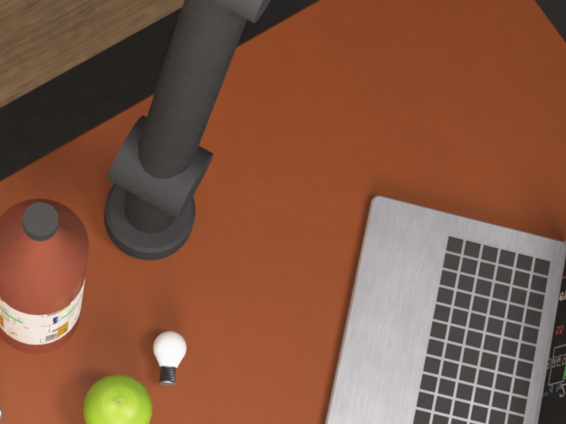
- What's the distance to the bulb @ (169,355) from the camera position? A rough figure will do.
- 1.8m
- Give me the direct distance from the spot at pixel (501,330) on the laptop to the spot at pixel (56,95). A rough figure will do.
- 1.1m
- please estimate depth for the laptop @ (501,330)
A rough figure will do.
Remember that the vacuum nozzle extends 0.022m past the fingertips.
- 1.9m
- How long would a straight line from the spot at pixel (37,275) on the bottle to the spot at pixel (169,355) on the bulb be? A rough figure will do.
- 0.3m
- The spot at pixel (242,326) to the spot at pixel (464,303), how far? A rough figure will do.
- 0.2m
